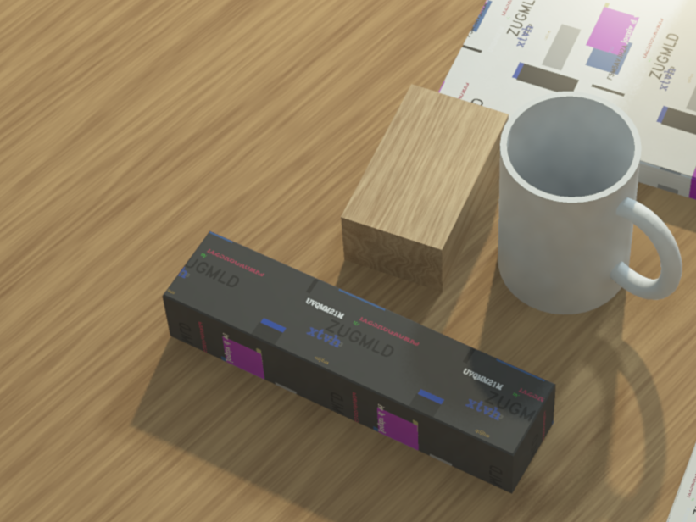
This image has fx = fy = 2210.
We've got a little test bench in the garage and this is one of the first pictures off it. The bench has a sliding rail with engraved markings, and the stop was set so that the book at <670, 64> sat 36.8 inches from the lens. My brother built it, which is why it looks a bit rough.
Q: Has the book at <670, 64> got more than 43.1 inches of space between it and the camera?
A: No
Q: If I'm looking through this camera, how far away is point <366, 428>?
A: Roughly 33.6 inches
